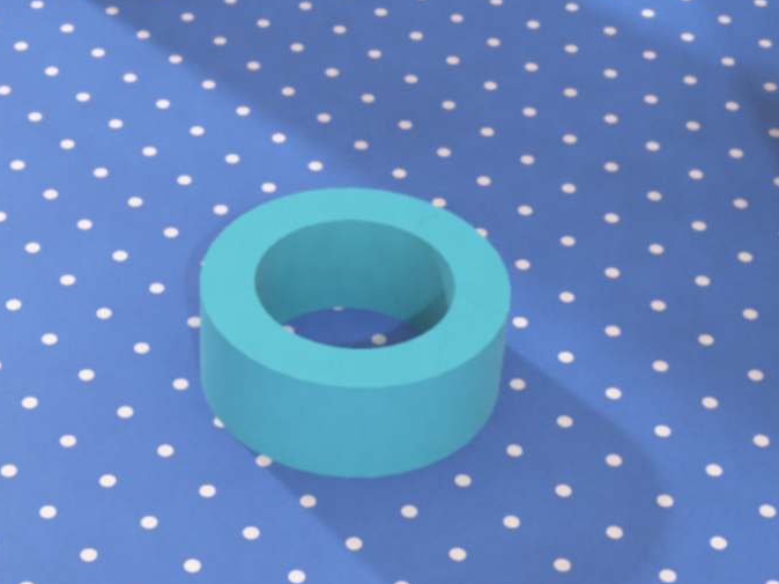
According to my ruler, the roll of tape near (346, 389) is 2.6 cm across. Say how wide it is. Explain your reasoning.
True span = 2.6 cm, as given
Answer: 2.6 cm
